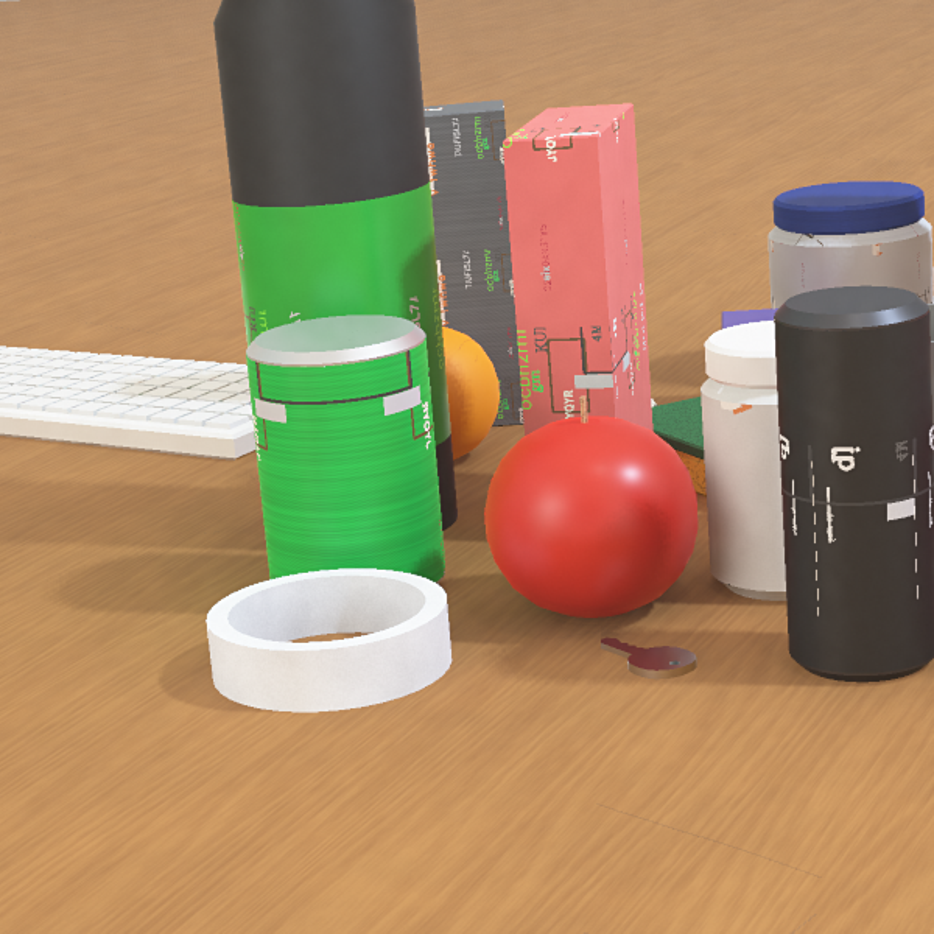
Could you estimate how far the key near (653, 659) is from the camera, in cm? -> ~86.4 cm
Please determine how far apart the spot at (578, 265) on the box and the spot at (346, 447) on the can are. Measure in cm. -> ~13.3 cm
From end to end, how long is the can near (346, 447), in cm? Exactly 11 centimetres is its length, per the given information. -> 11 cm
